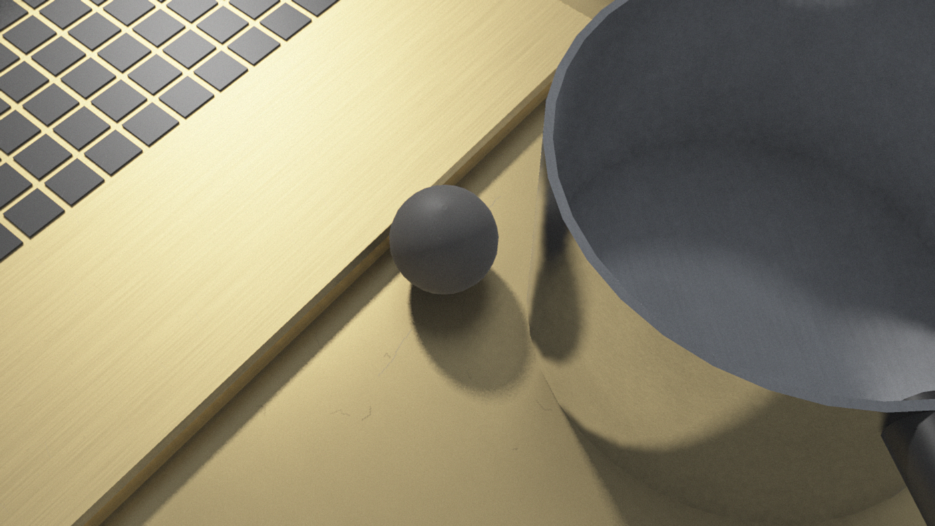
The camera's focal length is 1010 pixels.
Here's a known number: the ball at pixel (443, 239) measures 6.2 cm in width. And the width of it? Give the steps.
Actual size ≈ 6.2 cm (from the question)
No estimate is needed, so the answer is 6.2 cm.
